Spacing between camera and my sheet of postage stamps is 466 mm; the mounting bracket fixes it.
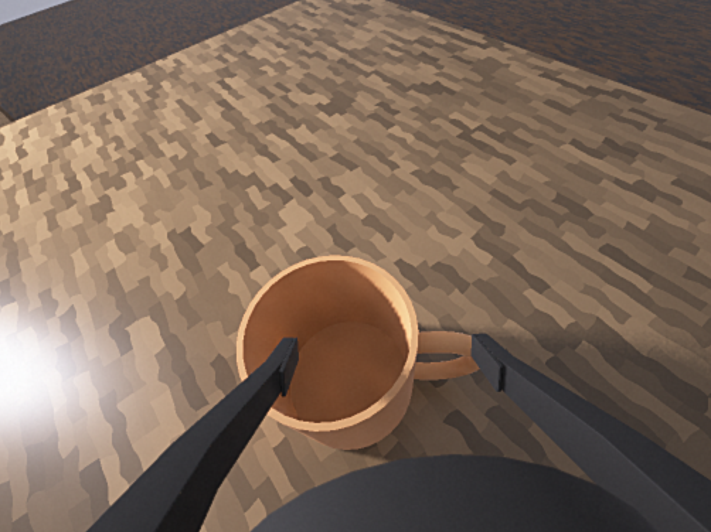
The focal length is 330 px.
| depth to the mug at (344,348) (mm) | 230 |
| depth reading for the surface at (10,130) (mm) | 454 |
